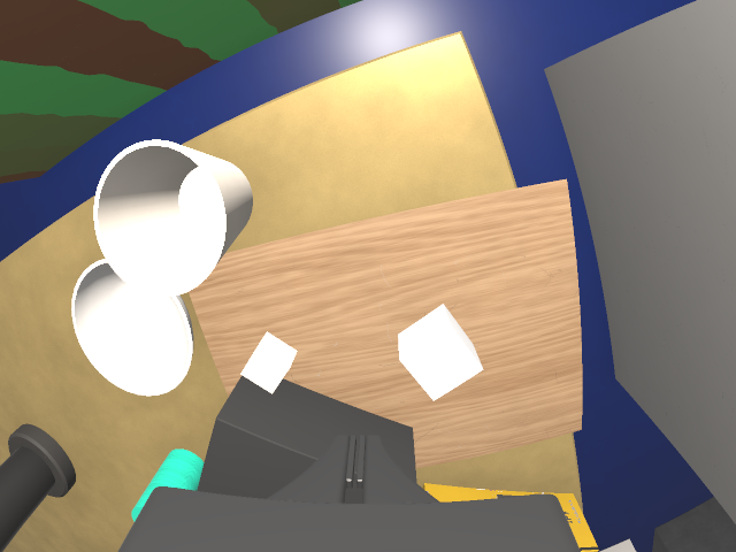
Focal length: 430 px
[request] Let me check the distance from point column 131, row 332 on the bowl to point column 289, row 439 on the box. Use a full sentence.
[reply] A straight line from point column 131, row 332 on the bowl to point column 289, row 439 on the box would be 155 mm long.
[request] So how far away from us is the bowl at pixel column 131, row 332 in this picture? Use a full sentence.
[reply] The camera is separated from the bowl at pixel column 131, row 332 by 297 mm.
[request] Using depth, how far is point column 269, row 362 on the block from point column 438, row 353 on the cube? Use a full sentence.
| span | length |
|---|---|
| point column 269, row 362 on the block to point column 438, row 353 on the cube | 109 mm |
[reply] Measured point to point, point column 269, row 362 on the block and point column 438, row 353 on the cube are 109 mm apart.
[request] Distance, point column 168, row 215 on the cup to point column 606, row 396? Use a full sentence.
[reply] A string stretched from point column 168, row 215 on the cup to point column 606, row 396 would measure 1143 mm.
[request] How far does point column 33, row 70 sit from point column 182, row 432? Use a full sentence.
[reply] The segment joining point column 182, row 432 and point column 33, row 70 has a length of 558 mm.
